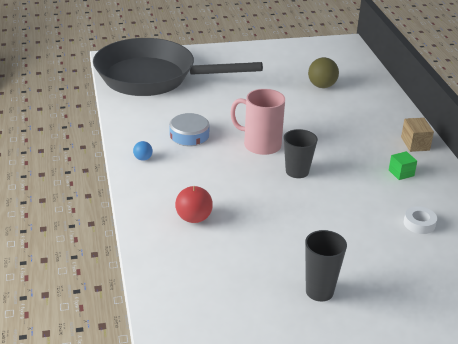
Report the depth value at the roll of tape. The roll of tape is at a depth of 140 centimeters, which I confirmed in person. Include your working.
Distance ~ 140.0 cm (given)
So the depth is 140.0 cm.
